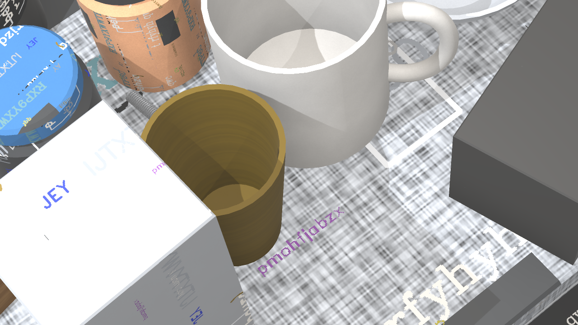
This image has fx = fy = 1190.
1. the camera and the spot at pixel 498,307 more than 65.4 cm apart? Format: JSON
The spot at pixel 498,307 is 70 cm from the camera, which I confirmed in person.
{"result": true}
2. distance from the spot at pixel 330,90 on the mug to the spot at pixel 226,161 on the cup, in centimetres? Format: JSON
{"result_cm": 9.1}
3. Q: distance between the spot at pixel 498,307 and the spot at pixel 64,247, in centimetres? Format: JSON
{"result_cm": 29.8}
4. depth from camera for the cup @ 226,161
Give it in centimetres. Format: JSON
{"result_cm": 72.6}
